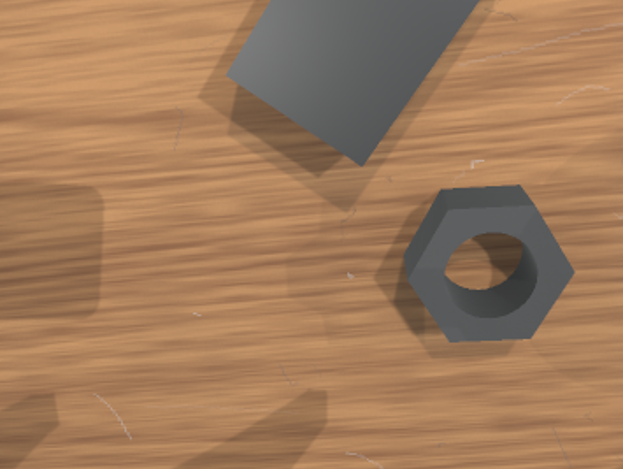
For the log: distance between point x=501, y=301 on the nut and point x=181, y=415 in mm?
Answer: ~109 mm.
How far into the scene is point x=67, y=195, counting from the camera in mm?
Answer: ~227 mm.
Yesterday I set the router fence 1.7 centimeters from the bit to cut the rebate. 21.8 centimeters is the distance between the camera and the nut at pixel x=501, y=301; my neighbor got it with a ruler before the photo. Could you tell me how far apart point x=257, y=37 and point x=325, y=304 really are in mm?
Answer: ~86 mm.
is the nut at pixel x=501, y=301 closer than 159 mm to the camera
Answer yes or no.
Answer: No.
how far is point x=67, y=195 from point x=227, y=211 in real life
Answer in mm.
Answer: ~47 mm.
